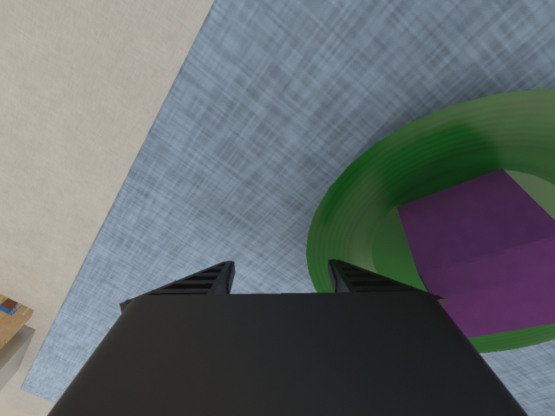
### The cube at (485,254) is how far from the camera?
11.8 cm

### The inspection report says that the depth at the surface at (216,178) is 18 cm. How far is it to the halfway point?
9 cm

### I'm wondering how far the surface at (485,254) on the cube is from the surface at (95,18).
109.6 cm

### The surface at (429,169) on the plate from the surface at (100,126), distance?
116.6 cm

